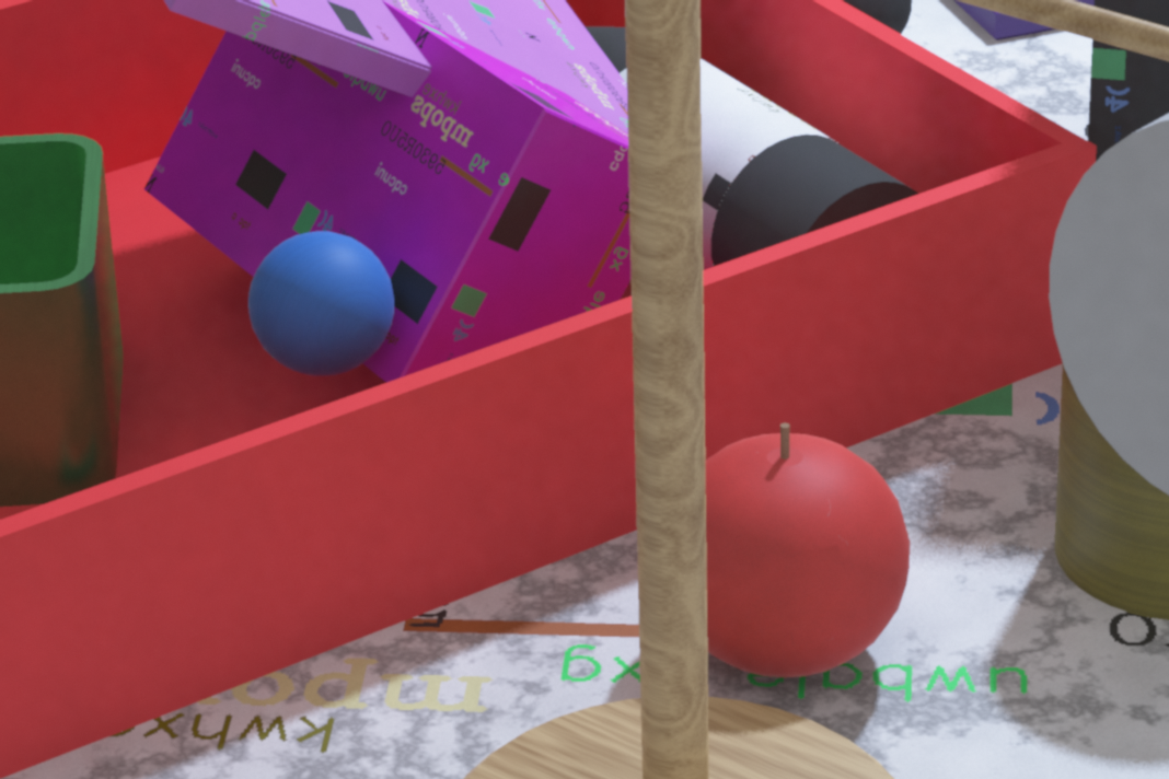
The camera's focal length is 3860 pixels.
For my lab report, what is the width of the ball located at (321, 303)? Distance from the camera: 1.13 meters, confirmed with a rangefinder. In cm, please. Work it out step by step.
Distance ≈ 113.0 cm (from the question)
Endpoints: (249, 304), (393, 304)
Span in the image = 393 - 249 = 144 px
Physical span = distance * span in the image / focal length = 113.0 * 144 / 3860 = 4.2 cm
